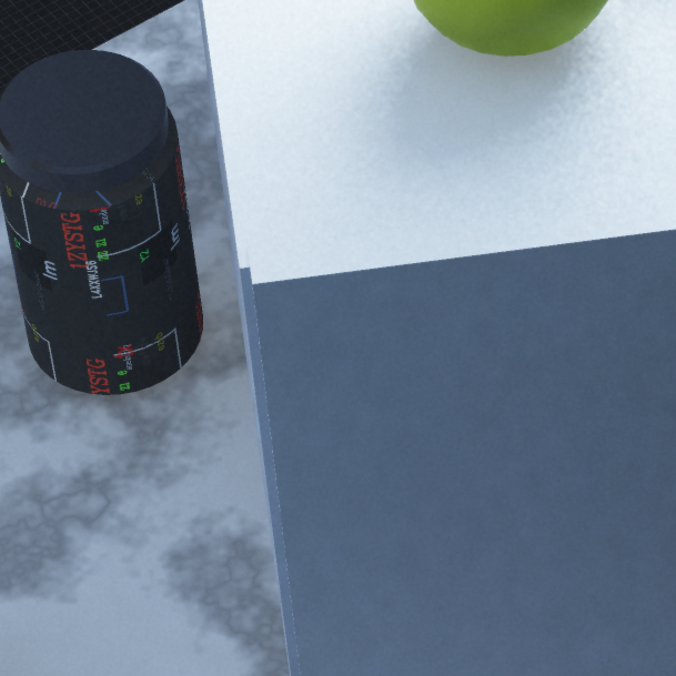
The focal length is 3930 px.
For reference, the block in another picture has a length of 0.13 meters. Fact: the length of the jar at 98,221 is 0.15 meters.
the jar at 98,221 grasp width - 0.07 meters
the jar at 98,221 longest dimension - 0.15 meters
